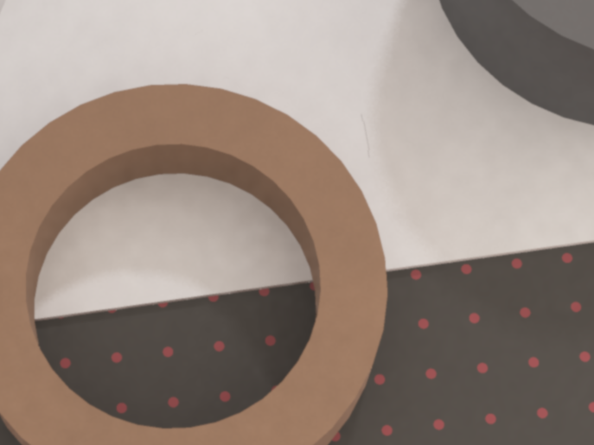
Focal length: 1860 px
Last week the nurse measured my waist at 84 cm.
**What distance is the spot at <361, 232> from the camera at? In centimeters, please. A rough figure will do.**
48

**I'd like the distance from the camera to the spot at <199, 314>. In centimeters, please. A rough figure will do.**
50

